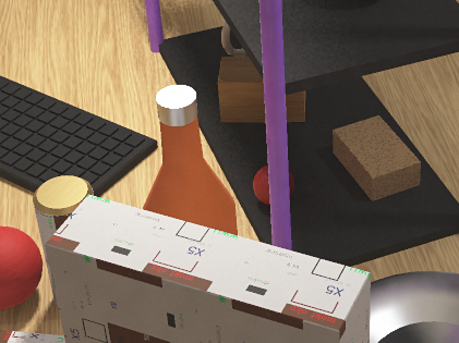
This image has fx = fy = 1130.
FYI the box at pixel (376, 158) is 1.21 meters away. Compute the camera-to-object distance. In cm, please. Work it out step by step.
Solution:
Depth = 121.0 cm, as given
No estimate is needed, so the answer is 121.0 cm.
